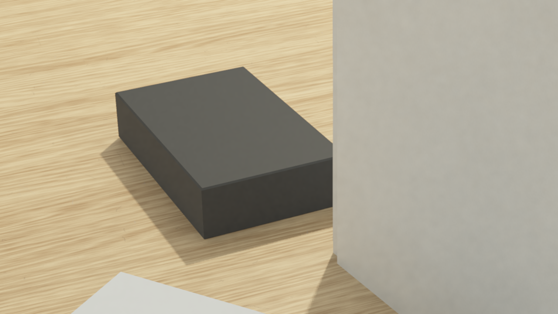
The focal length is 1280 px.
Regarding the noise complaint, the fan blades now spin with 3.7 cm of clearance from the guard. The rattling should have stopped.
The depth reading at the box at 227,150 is 61.2 cm.
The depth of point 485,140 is 45.1 cm.
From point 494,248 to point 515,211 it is 2.2 cm.
